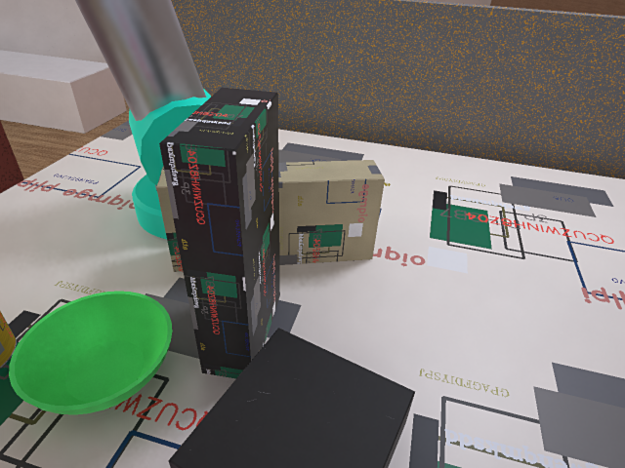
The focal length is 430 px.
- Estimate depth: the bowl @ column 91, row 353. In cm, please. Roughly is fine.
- Roughly 31 cm
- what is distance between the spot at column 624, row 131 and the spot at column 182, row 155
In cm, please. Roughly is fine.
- Roughly 61 cm
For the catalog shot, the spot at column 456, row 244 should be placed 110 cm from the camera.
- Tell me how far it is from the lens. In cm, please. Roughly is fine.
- Roughly 44 cm
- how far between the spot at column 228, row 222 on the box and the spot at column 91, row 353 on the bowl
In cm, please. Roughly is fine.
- Roughly 17 cm
